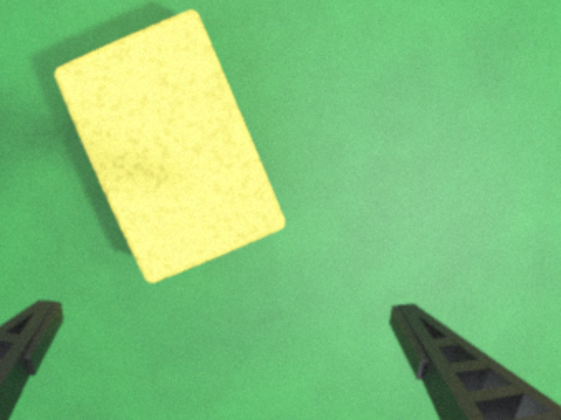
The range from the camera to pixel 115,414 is 270 mm.
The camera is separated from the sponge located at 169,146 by 213 mm.
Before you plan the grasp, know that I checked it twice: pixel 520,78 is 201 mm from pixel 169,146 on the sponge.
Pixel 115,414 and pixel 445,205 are 218 mm apart.
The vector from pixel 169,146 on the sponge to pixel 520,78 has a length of 201 mm.
